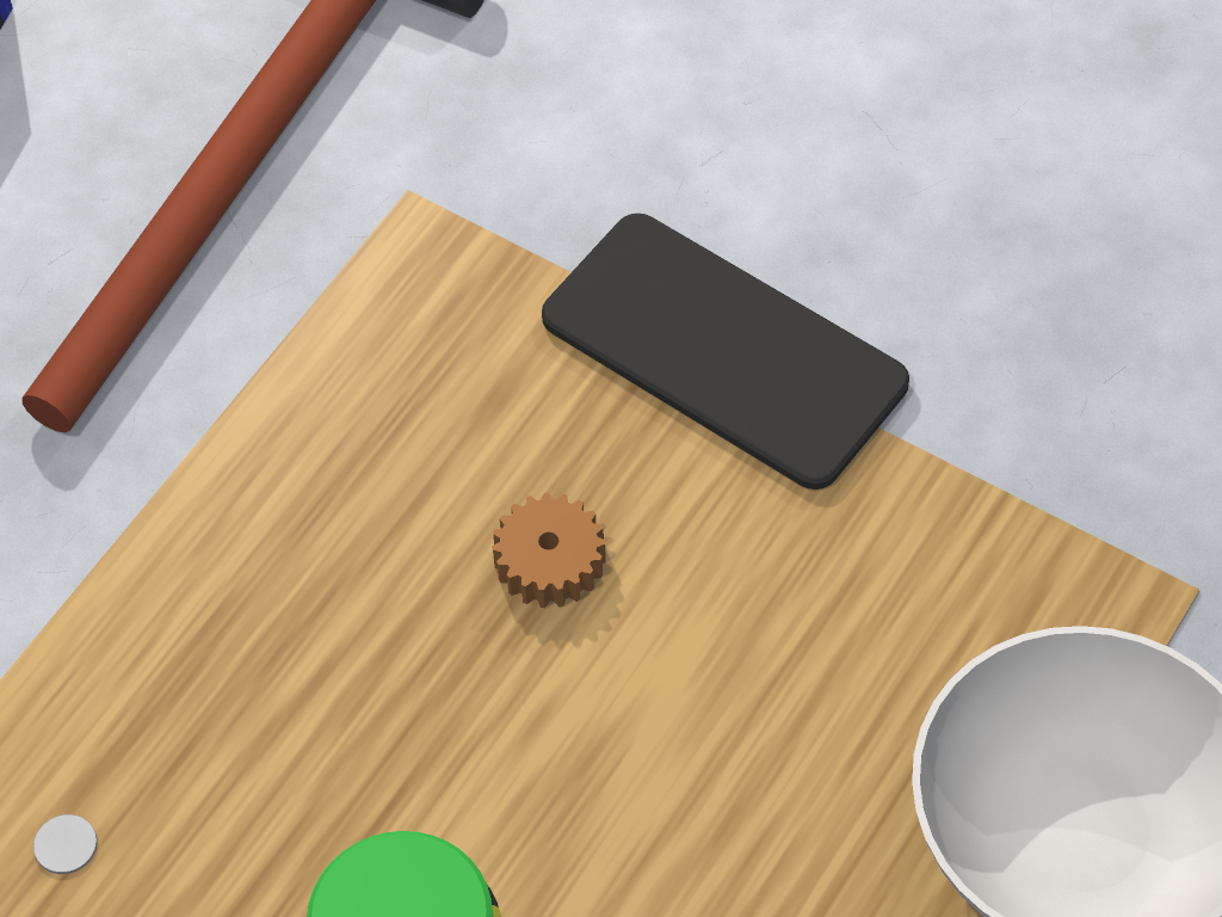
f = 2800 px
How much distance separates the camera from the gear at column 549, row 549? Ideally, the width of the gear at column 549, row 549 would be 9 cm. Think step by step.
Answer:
Actual size: about 4.6 cm
Endpoints: (493, 550), (604, 550)
Size in pixels = 604 - 493 = 111 px
Depth = focal length * actual size / size in pixels = 2800 * 4.6 / 111 = 116.0 cm
